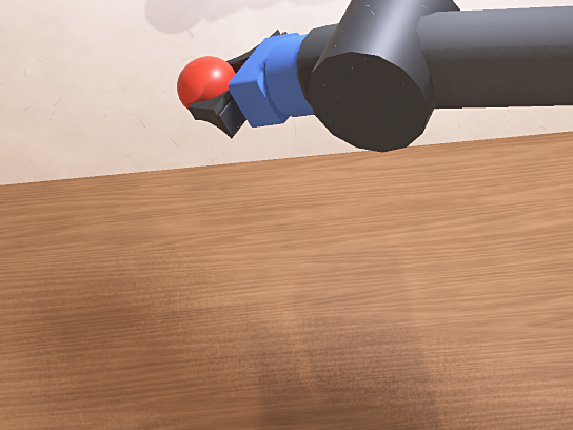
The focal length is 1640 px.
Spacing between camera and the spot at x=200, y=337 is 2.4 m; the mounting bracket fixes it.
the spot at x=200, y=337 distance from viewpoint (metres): 2.4
